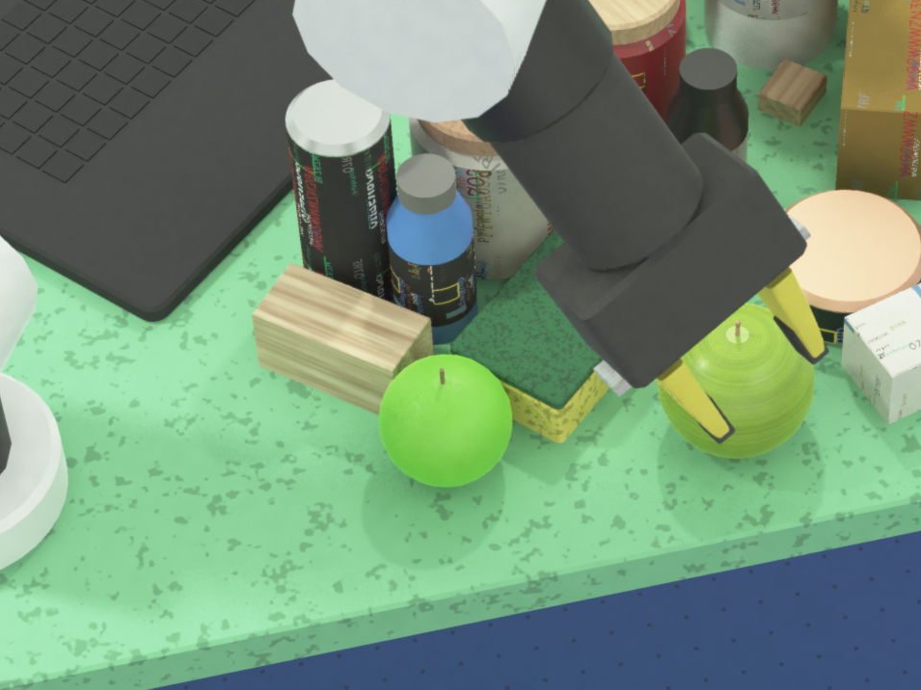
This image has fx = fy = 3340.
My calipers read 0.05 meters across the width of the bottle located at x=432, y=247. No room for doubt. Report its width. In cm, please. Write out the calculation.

Physical span = 5.0 cm (from the question)
So the width is 5.0 cm.
